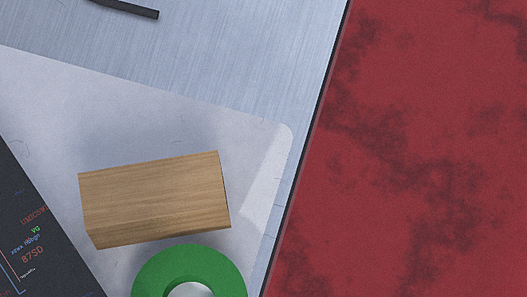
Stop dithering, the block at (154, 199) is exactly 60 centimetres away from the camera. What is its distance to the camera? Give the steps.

Depth ≈ 60.0 cm (your figure)
No estimate is needed, so the answer is 60.0 cm.
